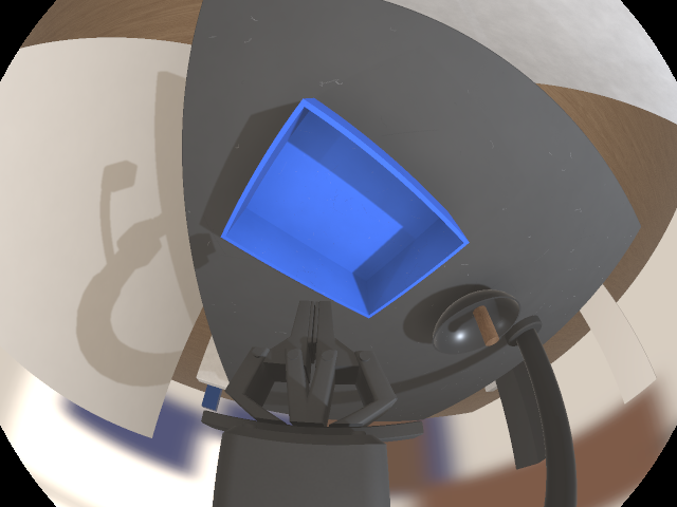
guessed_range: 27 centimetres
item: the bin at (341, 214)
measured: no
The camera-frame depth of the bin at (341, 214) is 23.9 centimetres.
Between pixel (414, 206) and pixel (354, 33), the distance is 17.6 centimetres.
